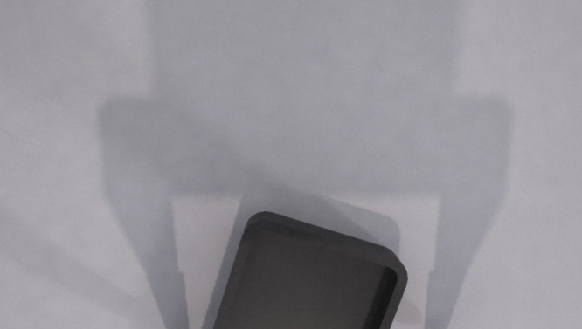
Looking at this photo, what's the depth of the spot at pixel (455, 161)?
15.1 cm or so.
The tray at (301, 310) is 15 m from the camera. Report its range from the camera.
About 15.4 cm, going by the photo. Is 15 m a typo?
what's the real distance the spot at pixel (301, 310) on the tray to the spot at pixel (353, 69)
I'd say 8.2 cm.
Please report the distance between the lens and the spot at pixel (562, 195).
Close to 15.4 cm.
